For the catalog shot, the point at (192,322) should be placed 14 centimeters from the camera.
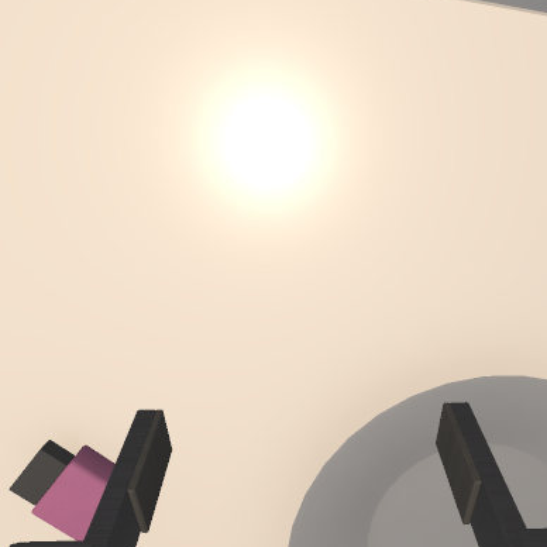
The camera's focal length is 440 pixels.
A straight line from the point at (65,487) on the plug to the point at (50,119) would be 13.7 centimeters long.
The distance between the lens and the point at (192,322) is 17.7 centimeters.
